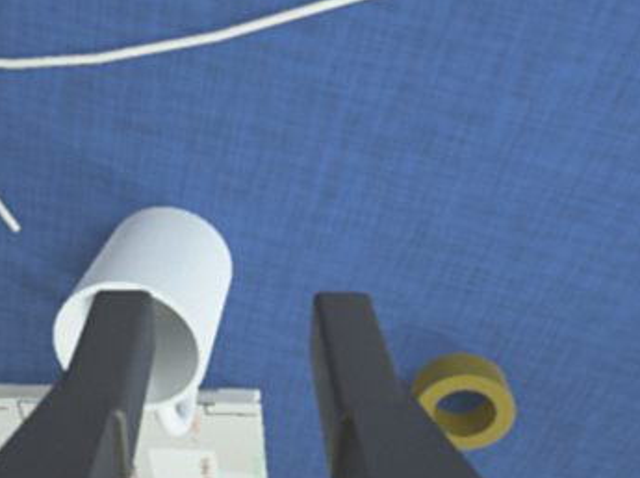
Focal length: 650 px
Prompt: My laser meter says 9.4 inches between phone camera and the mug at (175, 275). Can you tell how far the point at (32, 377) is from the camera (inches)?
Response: ~12.9 inches

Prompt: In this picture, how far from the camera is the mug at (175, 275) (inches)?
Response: 9.4 inches

